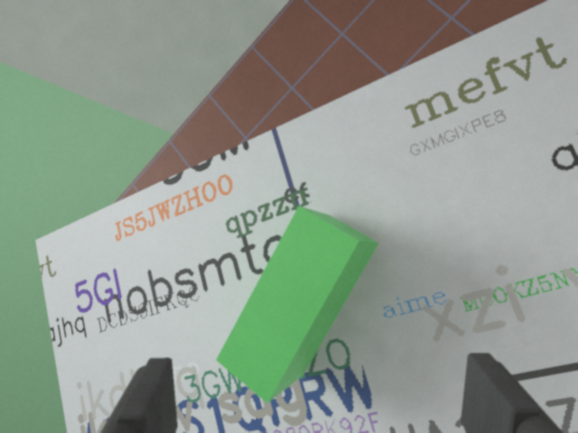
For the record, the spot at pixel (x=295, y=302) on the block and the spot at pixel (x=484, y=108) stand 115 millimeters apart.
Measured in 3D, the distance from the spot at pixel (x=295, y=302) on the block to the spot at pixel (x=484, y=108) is 115 millimeters.
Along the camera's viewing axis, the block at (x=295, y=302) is 158 millimeters out.
